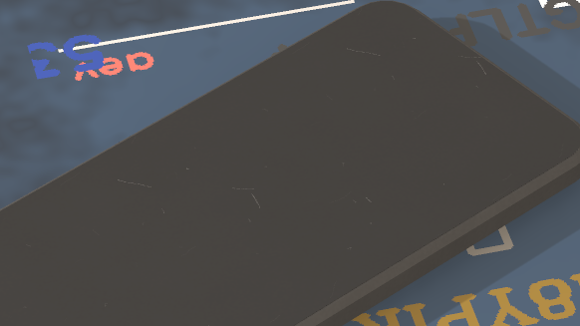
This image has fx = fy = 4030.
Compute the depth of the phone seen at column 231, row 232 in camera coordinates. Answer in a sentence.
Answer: The depth of the phone seen at column 231, row 232 is 0.918m.
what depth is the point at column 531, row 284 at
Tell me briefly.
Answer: The depth of the point at column 531, row 284 is 0.915m.
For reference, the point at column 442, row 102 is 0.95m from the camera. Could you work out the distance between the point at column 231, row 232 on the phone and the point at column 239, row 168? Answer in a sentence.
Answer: The straight-line distance between the point at column 231, row 232 on the phone and the point at column 239, row 168 is 0.022m.
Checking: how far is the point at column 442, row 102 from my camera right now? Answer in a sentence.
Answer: The camera is separated from the point at column 442, row 102 by 0.95m.
